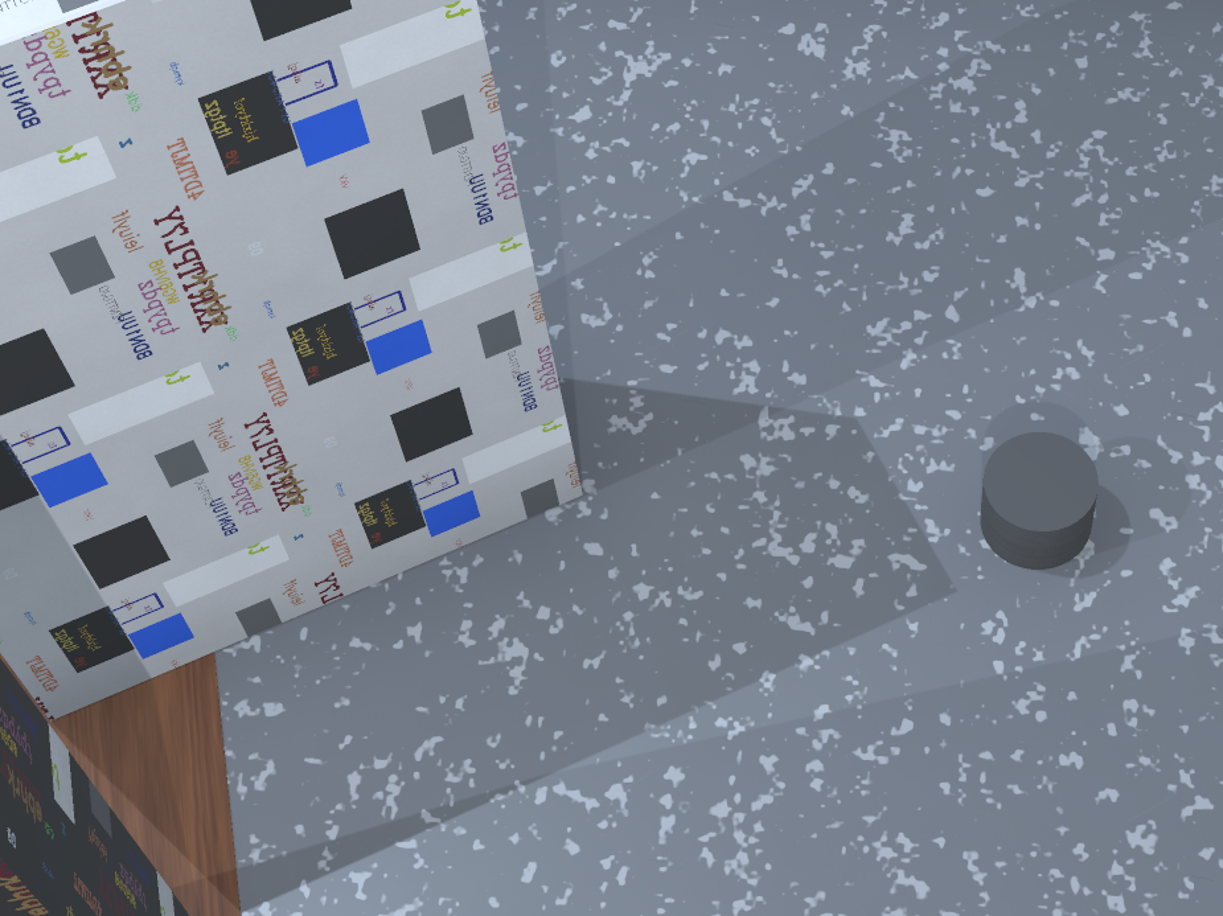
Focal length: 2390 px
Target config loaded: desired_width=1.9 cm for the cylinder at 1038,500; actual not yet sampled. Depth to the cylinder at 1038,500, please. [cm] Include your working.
Physical size ≈ 3.6 cm
Edges: (982, 491), (1094, 510)
Size in pixels = √((1094 − 982)² + (510 − 491)²) = 114 px
Distance from the camera = focal length × physical size / size in pixels = 2390 × 3.6 / 114 = 75.5 cm
